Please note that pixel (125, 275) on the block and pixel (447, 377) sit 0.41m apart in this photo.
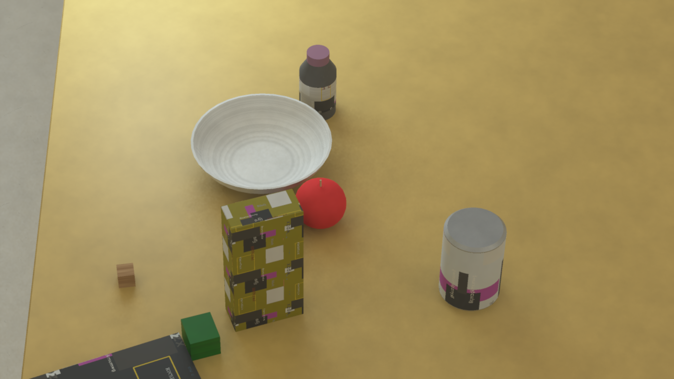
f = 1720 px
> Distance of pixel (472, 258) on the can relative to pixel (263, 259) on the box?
0.24m
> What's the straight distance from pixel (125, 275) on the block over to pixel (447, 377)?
0.41m
